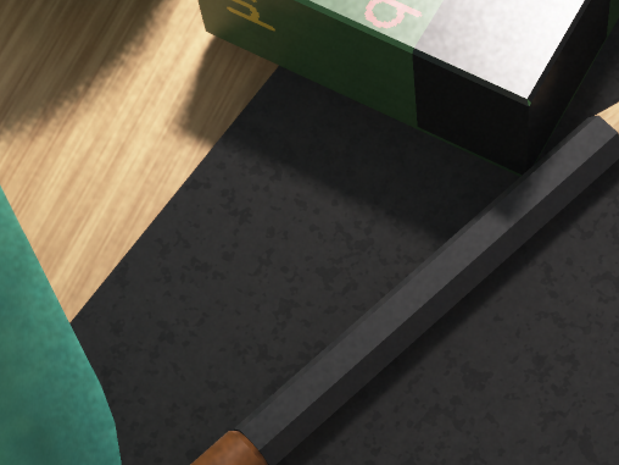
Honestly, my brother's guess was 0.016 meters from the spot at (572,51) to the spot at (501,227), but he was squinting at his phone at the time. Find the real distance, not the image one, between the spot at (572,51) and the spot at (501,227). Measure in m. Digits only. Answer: 0.033
